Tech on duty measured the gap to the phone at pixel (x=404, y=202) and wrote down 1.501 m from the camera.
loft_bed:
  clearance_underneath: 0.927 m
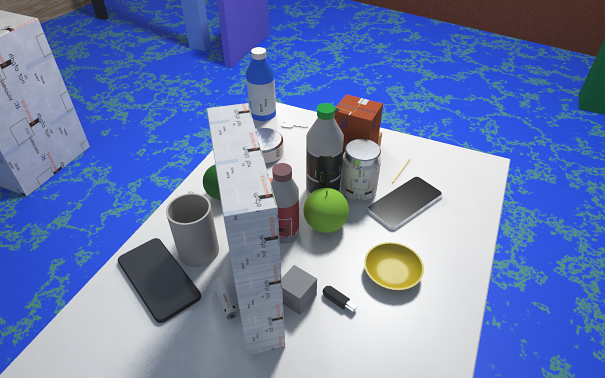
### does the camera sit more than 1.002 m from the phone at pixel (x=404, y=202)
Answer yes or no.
yes

